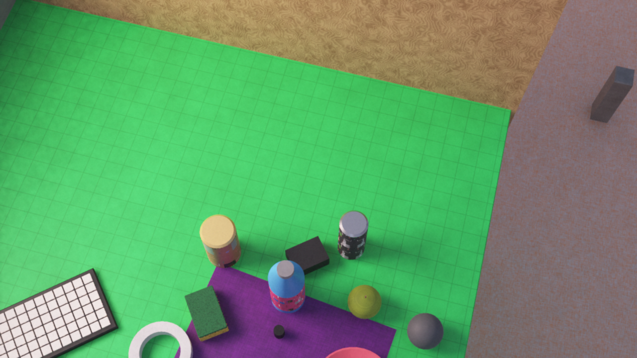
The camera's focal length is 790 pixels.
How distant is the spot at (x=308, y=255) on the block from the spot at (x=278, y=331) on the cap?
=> The distance is about 0.5 feet.
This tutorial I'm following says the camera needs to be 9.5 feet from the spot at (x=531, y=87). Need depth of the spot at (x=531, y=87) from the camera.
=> I'd say 8.9 feet.
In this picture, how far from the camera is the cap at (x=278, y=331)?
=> That's 4.8 feet.
